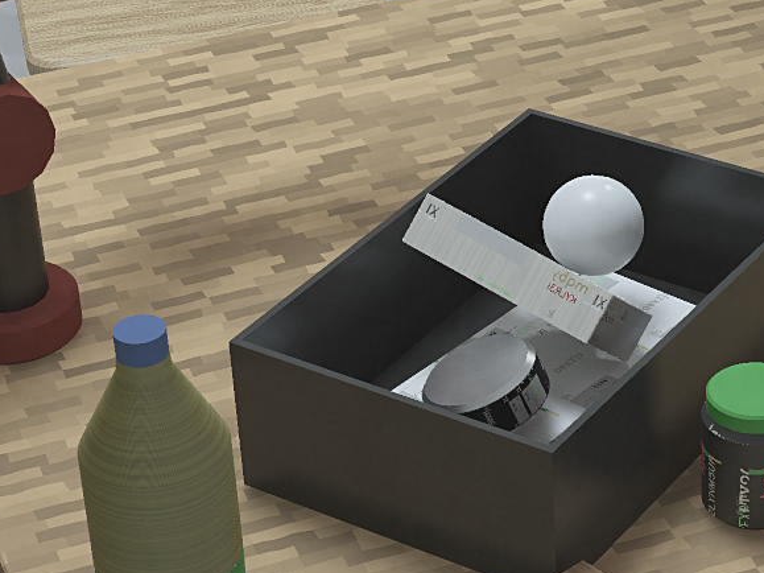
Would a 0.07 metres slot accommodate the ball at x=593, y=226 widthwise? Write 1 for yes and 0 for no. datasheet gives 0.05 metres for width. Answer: 1
